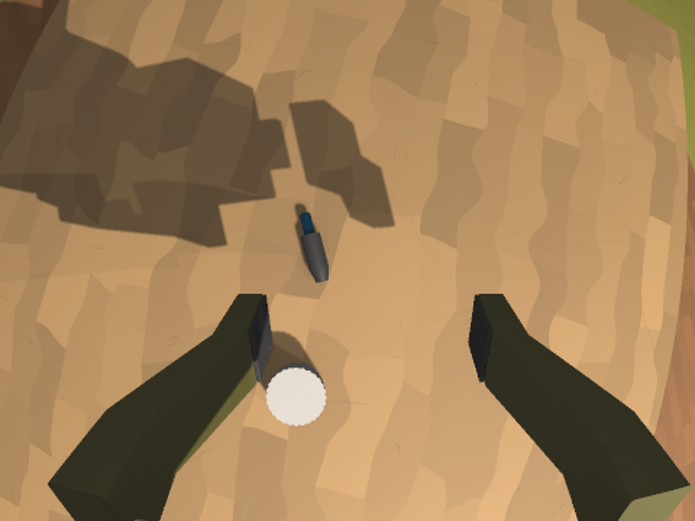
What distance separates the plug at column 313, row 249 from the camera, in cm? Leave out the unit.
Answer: 20.9
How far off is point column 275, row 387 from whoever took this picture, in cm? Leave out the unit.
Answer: 19.2
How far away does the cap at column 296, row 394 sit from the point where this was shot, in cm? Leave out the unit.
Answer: 19.3
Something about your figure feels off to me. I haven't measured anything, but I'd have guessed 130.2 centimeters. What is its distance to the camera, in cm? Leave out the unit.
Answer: 19.3
